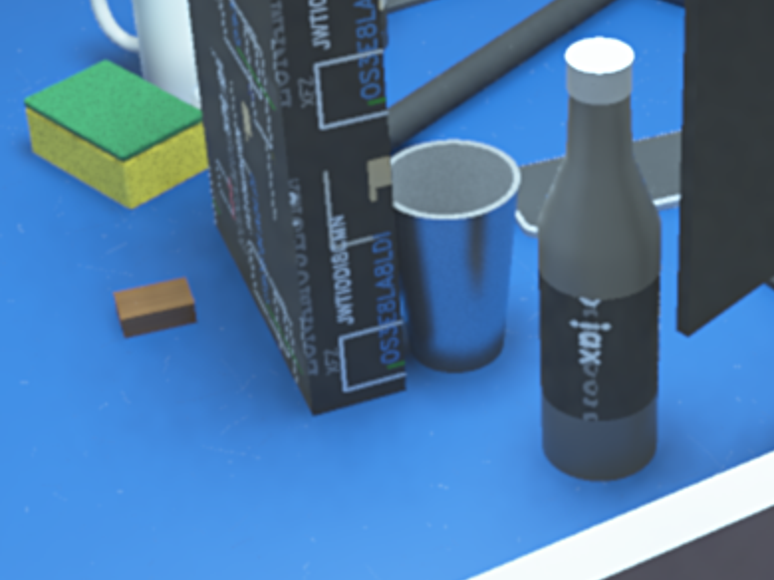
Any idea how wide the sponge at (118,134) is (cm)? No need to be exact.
Around 8cm across.
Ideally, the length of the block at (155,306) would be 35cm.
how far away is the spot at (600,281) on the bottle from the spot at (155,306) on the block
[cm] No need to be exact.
About 30cm, straight-line.
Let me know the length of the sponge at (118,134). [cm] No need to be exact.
I'd put the sponge at (118,134) at 11cm.
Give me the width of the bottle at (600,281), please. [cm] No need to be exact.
roughly 6cm
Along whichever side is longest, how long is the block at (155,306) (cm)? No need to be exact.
Looks like 4cm.
